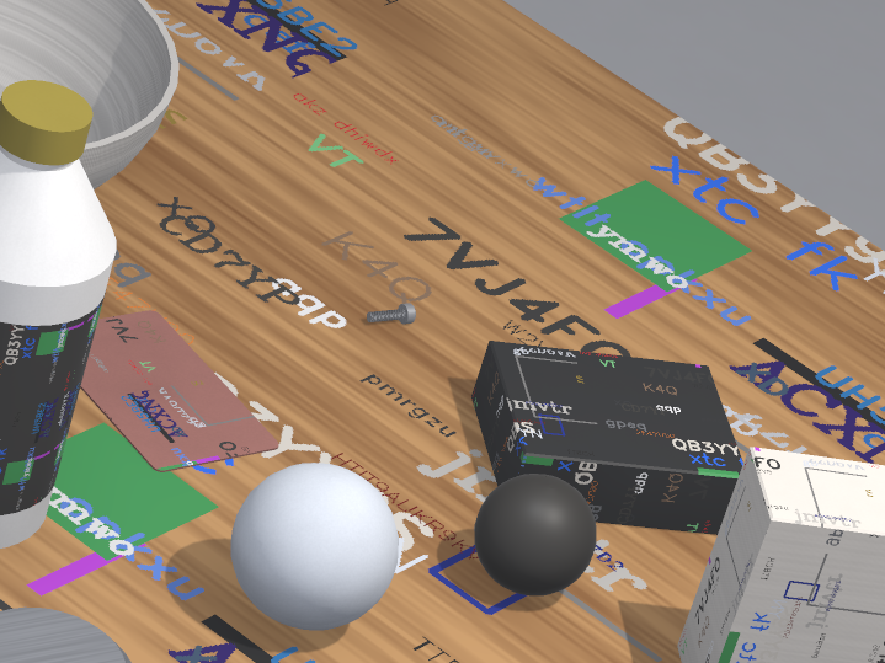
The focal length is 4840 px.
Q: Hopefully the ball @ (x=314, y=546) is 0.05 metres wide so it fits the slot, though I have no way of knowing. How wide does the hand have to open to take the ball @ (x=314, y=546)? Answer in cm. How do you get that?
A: Depth: about 162.4 cm
Edge pixels: (232, 546), (398, 546)
Span in the image = 398 - 232 = 166 px
Actual span = depth * span in the image / focal length = 162.4 * 166 / 4840 = 5.6 cm
